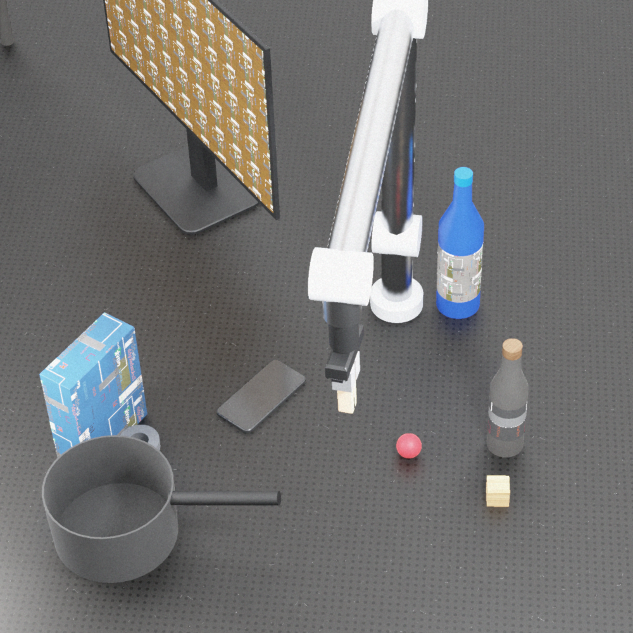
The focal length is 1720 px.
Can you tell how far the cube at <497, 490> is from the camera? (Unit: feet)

8.8

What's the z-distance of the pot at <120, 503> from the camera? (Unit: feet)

8.9

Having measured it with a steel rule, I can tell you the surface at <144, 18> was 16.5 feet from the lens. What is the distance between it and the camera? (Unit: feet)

16.5

